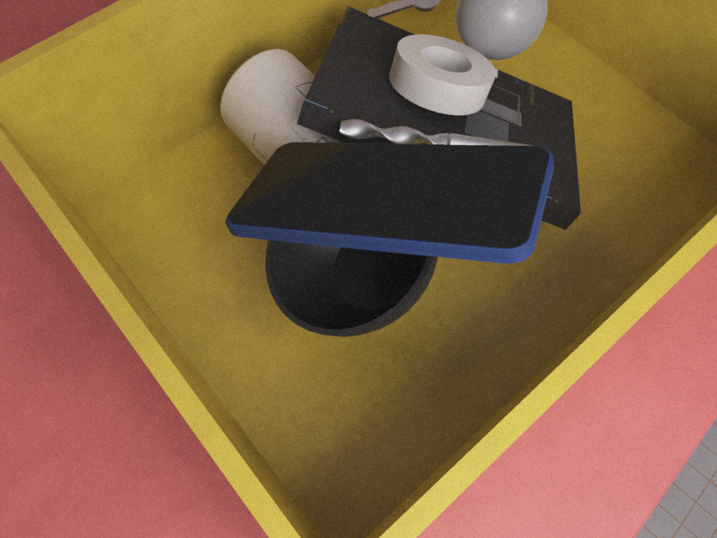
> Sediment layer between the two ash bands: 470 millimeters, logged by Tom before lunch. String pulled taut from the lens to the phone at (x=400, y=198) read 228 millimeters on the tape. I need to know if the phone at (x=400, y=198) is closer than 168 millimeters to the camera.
No
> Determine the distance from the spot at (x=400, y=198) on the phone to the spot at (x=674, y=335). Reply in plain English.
It comes to 196 millimeters.
